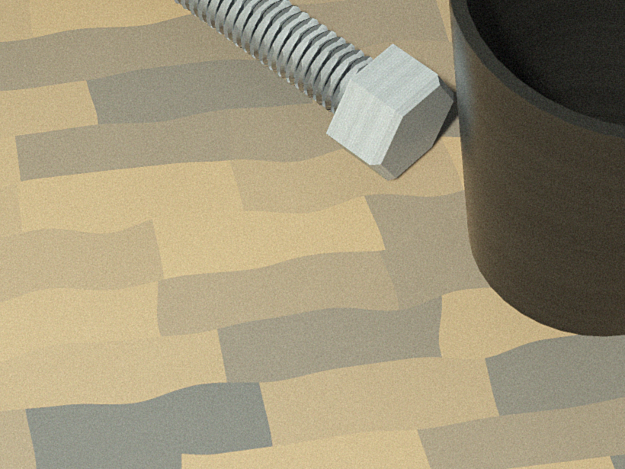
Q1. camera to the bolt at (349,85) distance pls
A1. 46.7 centimeters.

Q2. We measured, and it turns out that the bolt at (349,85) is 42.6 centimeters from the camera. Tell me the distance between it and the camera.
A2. 42.6 centimeters.

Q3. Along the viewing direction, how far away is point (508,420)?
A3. 40.6 centimeters.

